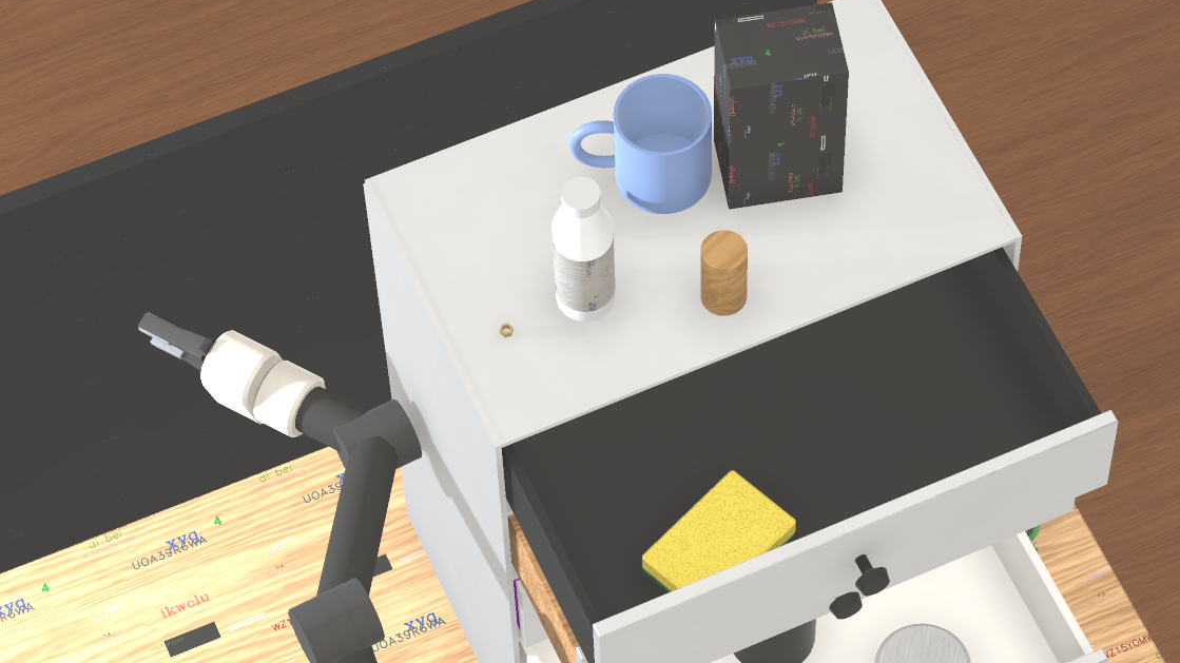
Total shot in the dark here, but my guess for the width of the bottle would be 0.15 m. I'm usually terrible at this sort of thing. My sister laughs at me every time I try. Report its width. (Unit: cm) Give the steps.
Depth ≈ 312.9 cm
Opposite edges: (554, 250), (613, 247)
Apparent span = √((613 − 554)² + (250 − 247)²) = 59 px
Focal length ≈ 4020 px
Actual span = depth × apparent span ÷ focal length = 312.9 × 59 ÷ 4020 = 4.6 cm
